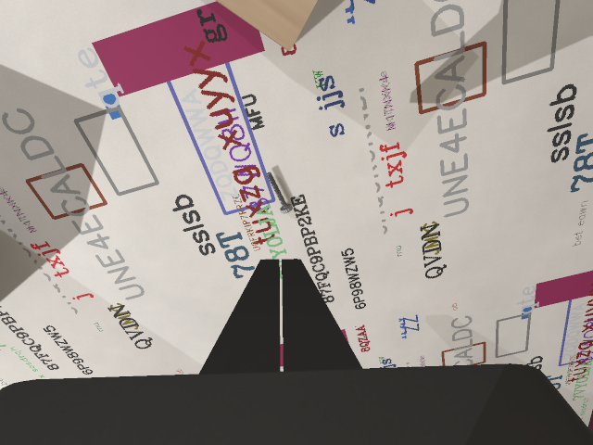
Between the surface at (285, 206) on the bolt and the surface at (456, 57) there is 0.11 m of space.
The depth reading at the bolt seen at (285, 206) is 0.18 m.
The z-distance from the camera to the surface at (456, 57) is 0.15 m.
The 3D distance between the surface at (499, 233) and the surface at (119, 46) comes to 0.23 m.
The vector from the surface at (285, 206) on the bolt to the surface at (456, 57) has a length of 0.11 m.
